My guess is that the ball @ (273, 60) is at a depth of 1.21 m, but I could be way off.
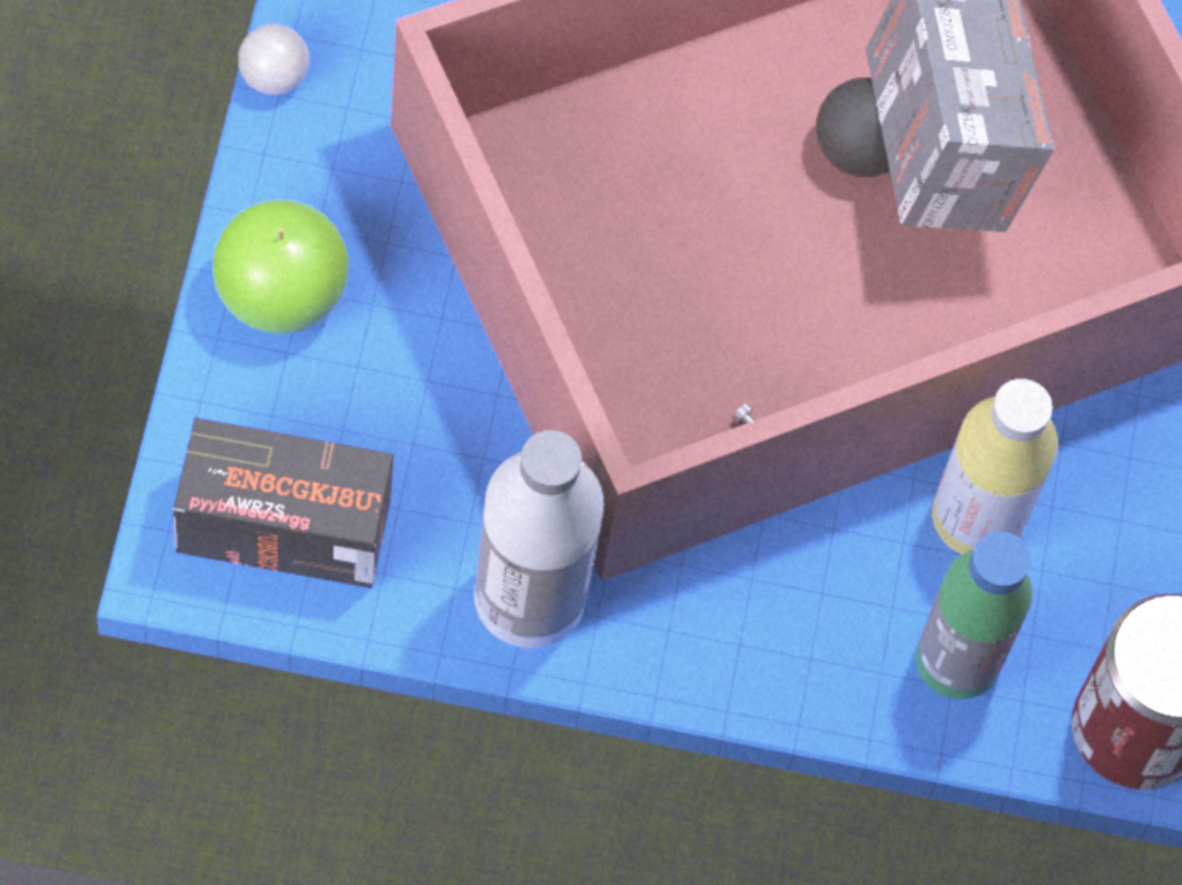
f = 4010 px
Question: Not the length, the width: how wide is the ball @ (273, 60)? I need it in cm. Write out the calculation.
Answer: Distance ≈ 224.3 cm
Opposite edges: (239, 59), (308, 59)
Apparent size = 308 - 239 = 69 px
True size = distance * apparent size / focal length = 224.3 * 69 / 4010 = 3.9 cm
